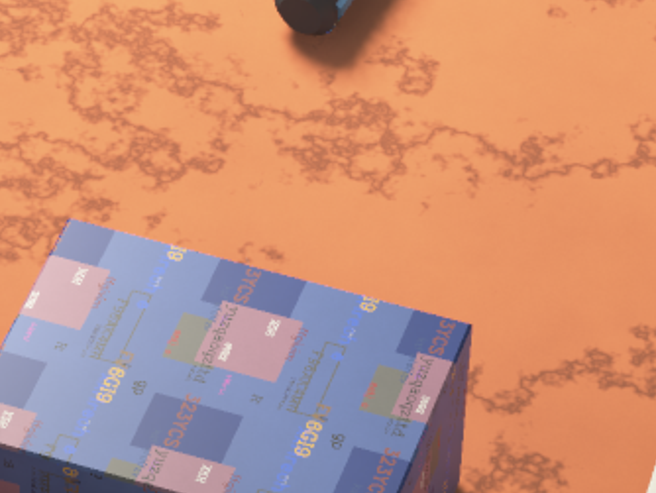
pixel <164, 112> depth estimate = 49 inches
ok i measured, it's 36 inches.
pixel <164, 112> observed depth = 36 inches
